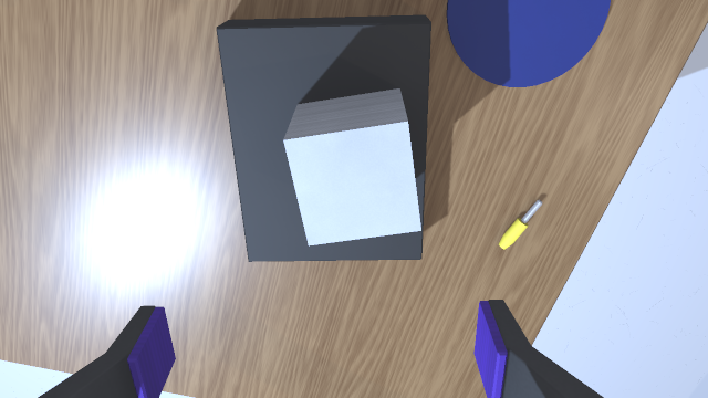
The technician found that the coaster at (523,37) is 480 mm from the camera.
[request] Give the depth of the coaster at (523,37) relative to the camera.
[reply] 480 mm
